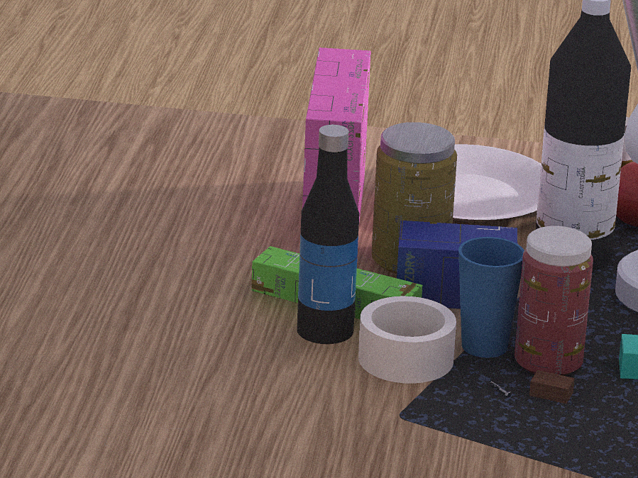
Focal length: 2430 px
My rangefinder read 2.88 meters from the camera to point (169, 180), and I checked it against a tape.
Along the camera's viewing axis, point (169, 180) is 2.88 meters out.
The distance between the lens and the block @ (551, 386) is 2.44 meters.
